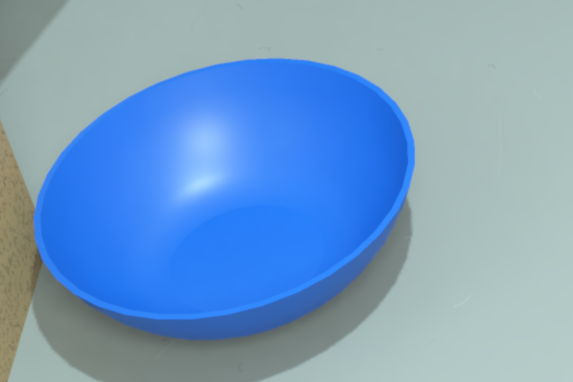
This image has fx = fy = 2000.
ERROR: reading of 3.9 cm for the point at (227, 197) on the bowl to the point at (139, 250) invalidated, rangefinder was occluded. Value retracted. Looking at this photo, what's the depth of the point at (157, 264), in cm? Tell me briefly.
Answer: 90.1 cm or so.
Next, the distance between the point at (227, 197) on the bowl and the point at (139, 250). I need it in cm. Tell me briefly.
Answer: roughly 5 cm
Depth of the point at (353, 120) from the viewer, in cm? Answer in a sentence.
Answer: Its depth is about 90.3 cm.
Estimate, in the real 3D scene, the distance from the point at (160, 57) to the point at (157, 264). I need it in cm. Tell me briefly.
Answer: Looks like 16.5 cm.
